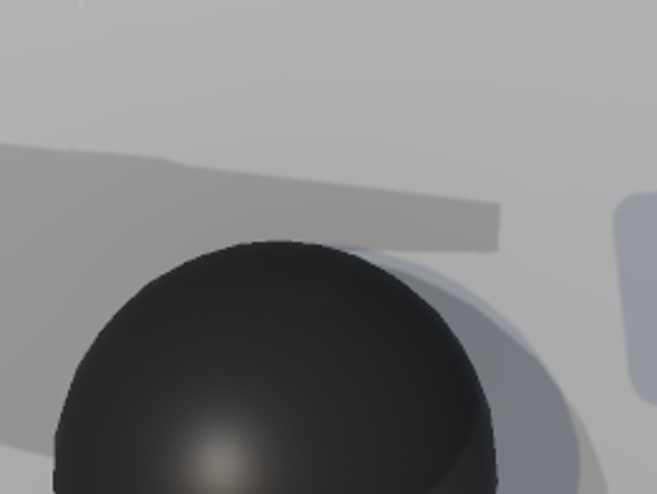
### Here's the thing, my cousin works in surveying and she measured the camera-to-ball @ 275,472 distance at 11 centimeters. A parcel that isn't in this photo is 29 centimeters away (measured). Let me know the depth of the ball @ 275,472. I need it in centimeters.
Based on your figure, 11 cm.

